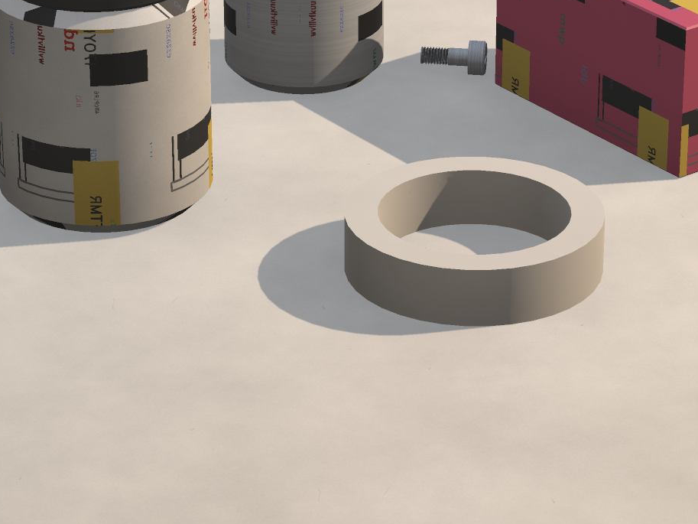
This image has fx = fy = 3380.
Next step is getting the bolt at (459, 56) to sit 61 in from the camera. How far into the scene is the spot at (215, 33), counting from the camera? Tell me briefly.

It's roughly 60.9 in from the lens.

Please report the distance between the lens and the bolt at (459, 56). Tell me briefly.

Depth: 59 in.

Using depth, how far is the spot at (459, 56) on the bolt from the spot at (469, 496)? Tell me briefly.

It's about 14.4 in.

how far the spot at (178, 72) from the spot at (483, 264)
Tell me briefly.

It's about 6 in.

